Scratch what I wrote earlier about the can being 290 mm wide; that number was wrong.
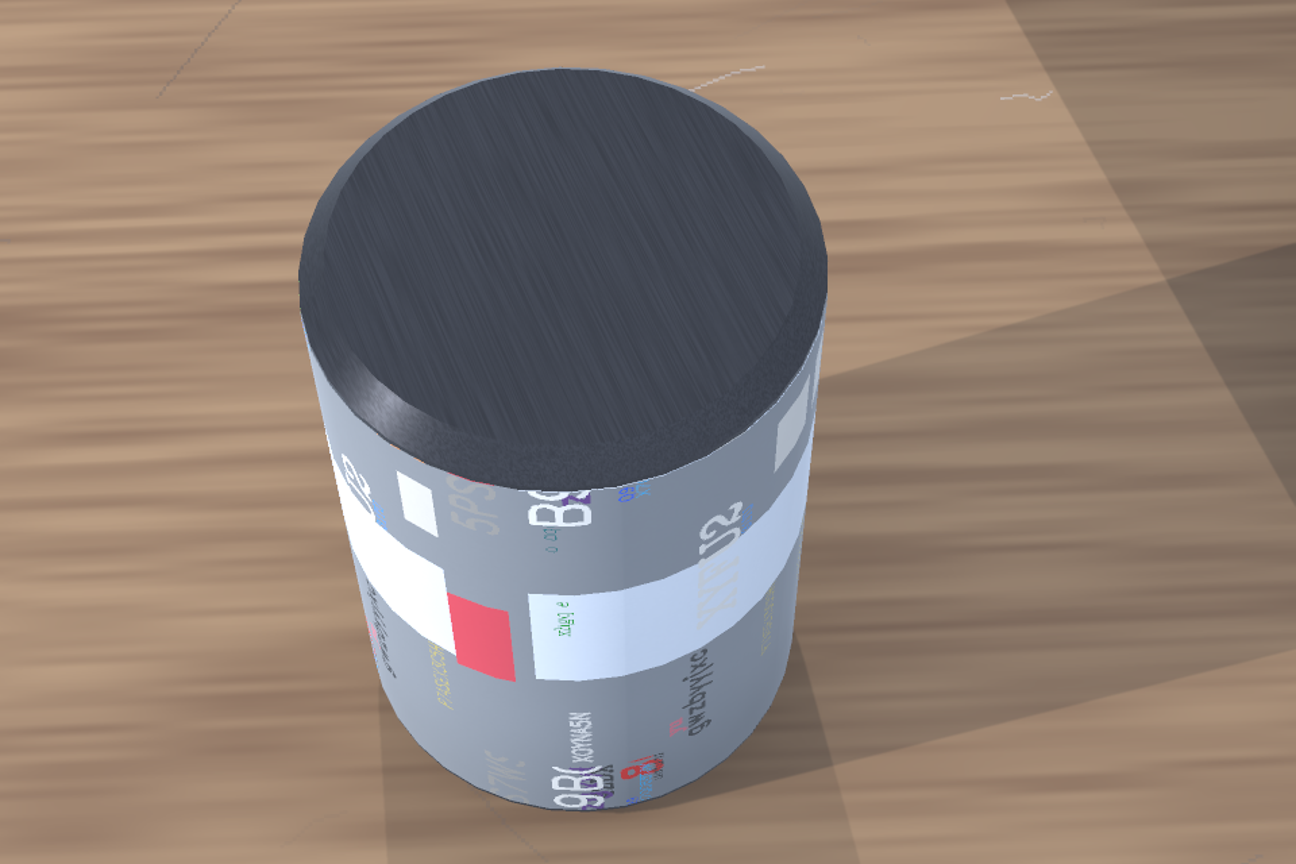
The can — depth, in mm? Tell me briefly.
Somewhere near 302 millimetres.
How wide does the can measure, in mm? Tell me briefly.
Approximately 71 millimetres.
